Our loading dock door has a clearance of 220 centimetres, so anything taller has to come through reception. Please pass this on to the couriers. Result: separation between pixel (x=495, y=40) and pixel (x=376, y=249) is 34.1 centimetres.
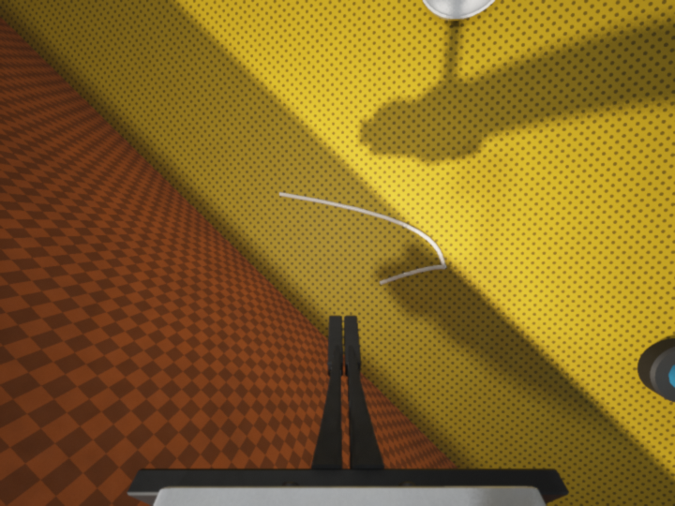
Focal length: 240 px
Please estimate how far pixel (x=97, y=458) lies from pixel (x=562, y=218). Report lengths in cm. 54.1 centimetres
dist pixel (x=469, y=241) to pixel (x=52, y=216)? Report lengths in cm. 49.9 centimetres
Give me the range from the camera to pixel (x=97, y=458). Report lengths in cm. 13.5 centimetres
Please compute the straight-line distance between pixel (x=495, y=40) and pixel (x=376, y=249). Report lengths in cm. 34.1 centimetres
